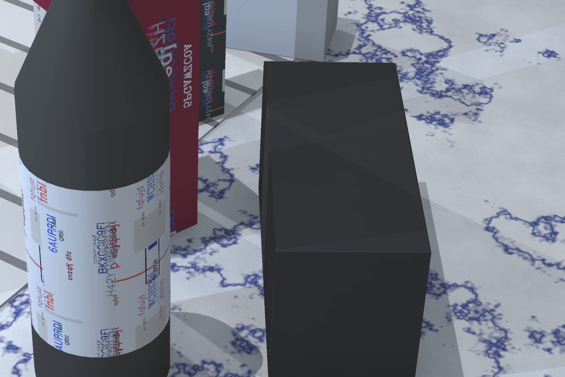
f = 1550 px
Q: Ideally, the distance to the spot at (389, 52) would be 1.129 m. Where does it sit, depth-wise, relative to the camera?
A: 1.146 m
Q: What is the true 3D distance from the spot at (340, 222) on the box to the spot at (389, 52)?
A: 0.35 m
